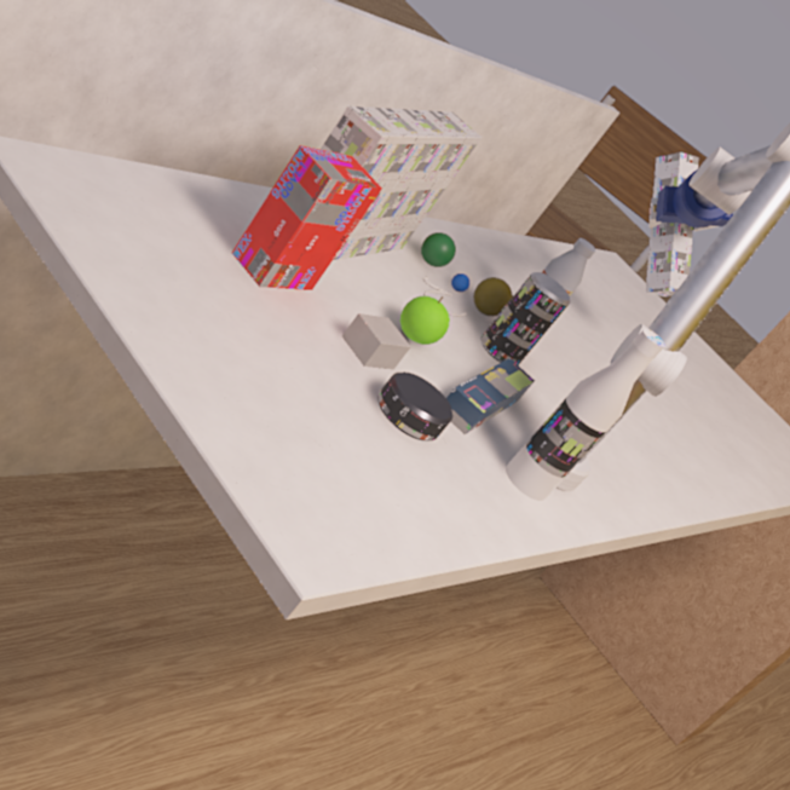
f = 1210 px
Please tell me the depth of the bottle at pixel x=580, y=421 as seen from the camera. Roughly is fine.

roughly 135 cm

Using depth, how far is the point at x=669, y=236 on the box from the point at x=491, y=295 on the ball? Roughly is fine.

roughly 31 cm

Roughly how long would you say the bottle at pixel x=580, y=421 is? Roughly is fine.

roughly 24 cm

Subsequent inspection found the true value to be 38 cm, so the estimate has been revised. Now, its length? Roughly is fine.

38 cm

